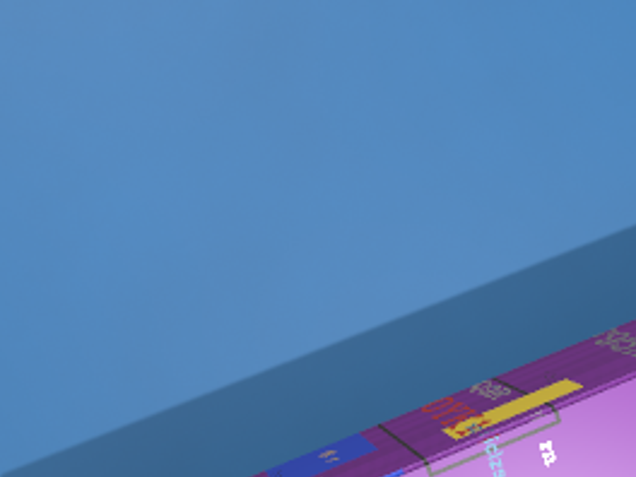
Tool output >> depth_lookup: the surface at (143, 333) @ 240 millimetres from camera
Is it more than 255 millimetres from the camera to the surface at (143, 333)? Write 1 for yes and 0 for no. 0
